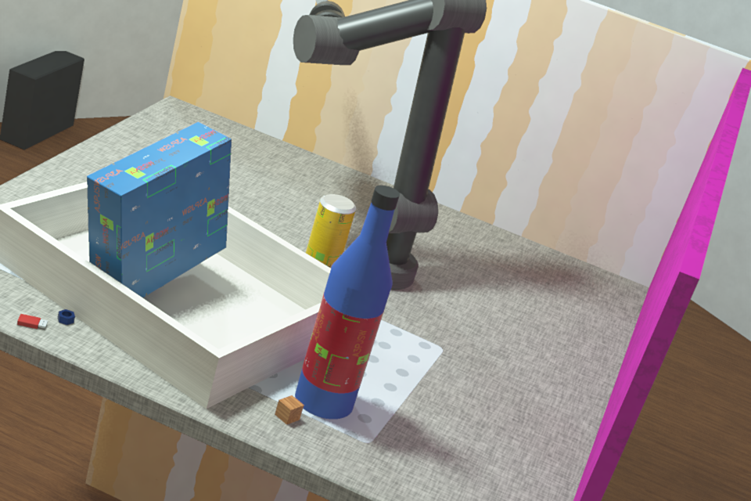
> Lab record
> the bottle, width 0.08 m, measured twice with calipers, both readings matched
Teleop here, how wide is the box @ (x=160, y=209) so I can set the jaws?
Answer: approximately 0.23 m
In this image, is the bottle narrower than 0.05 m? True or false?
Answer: false
